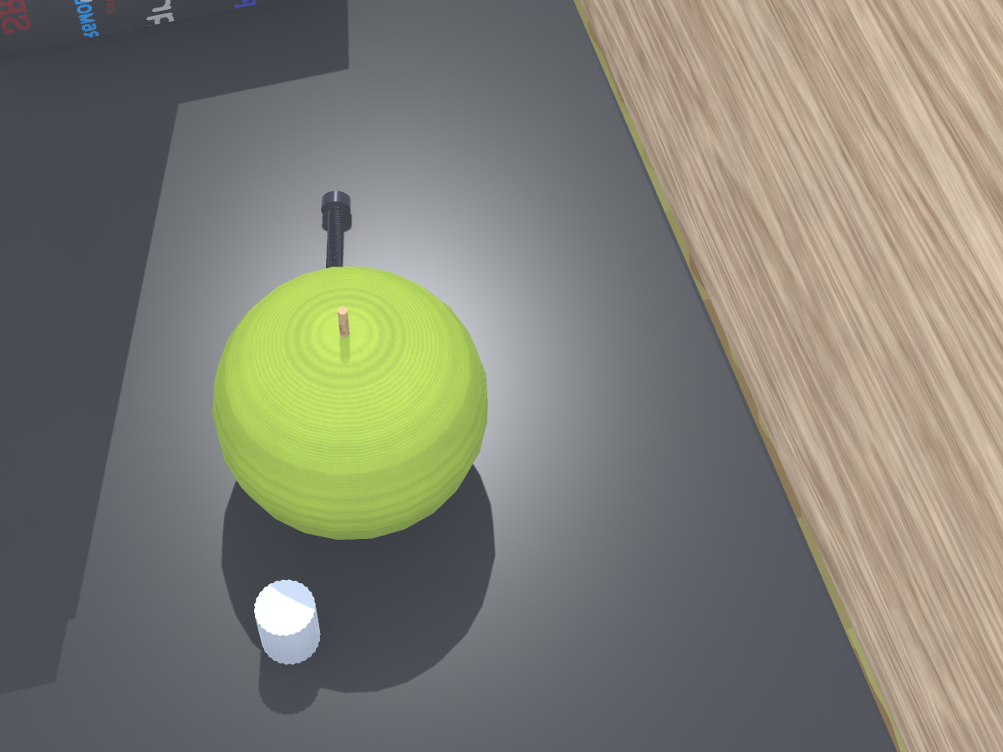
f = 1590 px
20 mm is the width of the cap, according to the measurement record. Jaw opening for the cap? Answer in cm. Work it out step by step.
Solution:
Physical span ≈ 2.0 cm, as given
So the width is 2.0 cm.
